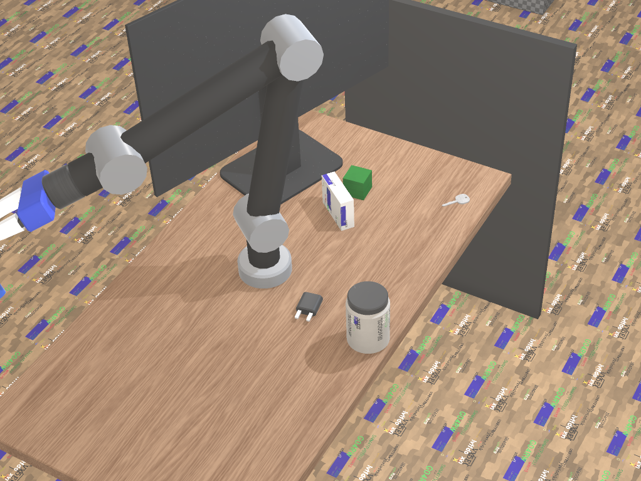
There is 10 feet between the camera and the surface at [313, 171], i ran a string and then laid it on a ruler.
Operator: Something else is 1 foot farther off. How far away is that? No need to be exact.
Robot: 11 feet.
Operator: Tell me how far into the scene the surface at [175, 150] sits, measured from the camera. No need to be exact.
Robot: 9 feet.
